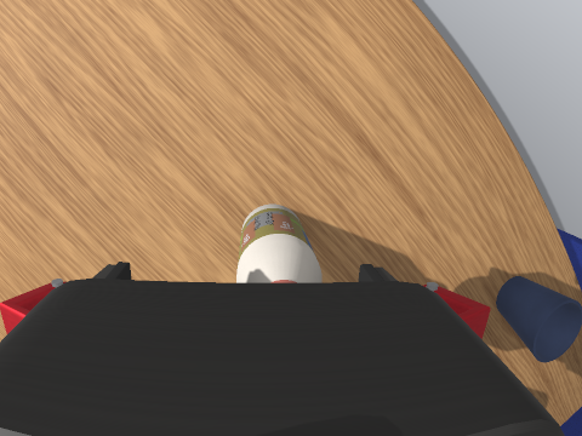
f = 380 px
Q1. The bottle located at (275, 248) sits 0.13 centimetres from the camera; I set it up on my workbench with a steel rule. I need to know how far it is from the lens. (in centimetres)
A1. Roughly 21.7 centimetres. The 0.13 centimetres figure must have the wrong number or unit.

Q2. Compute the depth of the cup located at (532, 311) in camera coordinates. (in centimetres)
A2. ~30.1 centimetres

